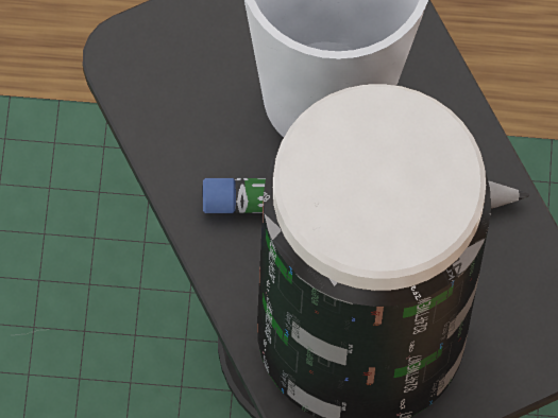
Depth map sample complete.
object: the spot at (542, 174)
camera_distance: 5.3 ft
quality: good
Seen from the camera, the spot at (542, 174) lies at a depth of 5.3 ft.
